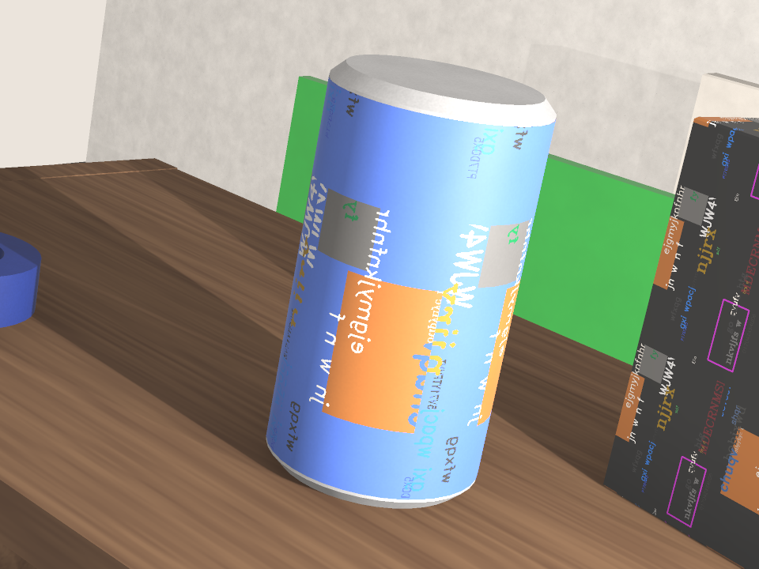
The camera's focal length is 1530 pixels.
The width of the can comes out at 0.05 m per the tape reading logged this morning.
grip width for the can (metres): 0.05
